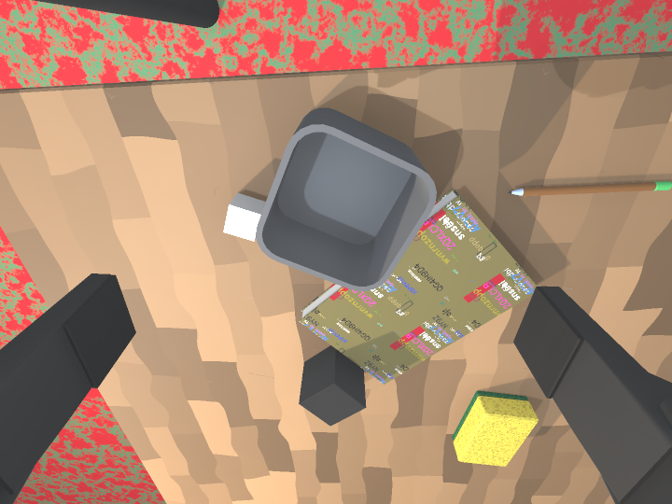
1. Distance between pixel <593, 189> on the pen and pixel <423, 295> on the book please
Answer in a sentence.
A straight line from pixel <593, 189> on the pen to pixel <423, 295> on the book would be 0.163 m long.
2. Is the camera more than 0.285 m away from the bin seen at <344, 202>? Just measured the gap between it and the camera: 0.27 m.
no
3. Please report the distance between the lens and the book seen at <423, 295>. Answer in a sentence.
The book seen at <423, 295> sits 0.297 m from the camera.
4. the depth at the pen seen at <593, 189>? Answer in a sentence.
The pen seen at <593, 189> is at a depth of 0.257 m.
